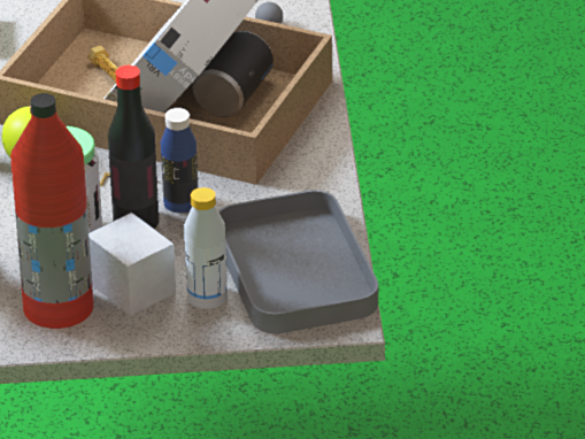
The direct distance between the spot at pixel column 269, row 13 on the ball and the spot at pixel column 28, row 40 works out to 0.35 meters.
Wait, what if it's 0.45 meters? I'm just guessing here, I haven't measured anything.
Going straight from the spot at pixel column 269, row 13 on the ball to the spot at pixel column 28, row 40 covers 0.35 meters.
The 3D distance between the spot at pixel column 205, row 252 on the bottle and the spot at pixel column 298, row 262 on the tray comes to 0.17 meters.
